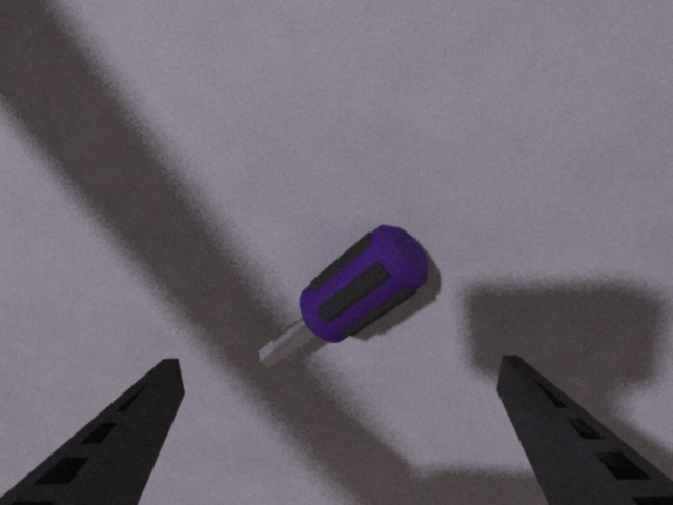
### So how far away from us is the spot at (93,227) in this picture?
5.8 in.

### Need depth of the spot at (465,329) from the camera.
5.6 in.

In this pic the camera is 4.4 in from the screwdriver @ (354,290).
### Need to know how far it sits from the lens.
4.4 in.

